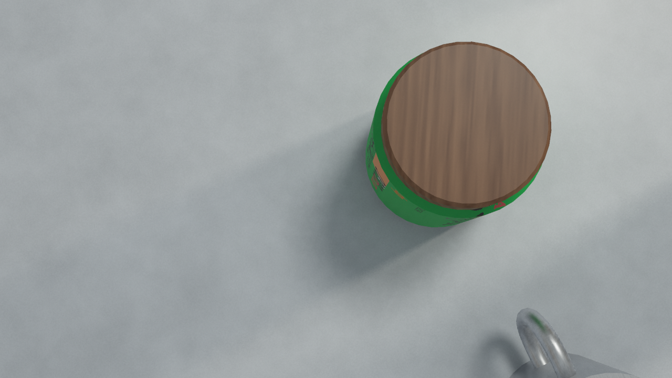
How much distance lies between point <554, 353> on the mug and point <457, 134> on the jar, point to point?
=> Around 5 inches
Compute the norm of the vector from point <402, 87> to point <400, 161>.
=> Around 1.4 inches
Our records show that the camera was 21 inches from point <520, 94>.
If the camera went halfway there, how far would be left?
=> 10.5 inches
